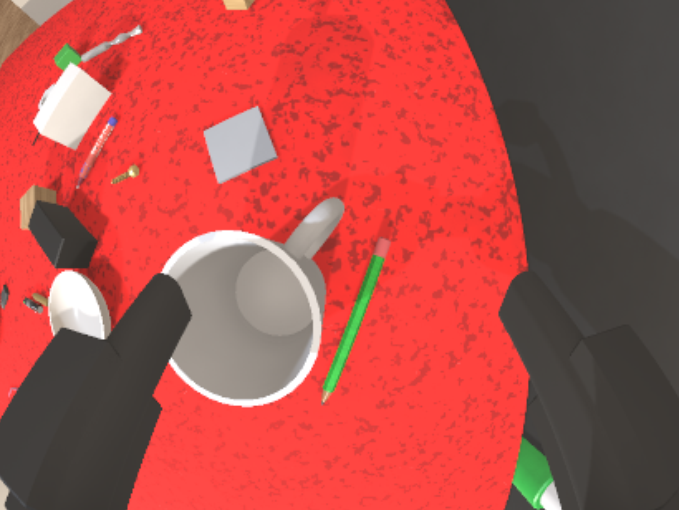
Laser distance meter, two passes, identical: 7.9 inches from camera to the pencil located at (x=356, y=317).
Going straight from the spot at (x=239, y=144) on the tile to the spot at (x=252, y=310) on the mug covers 5.2 inches.
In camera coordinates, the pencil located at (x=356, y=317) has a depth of 7.9 inches.
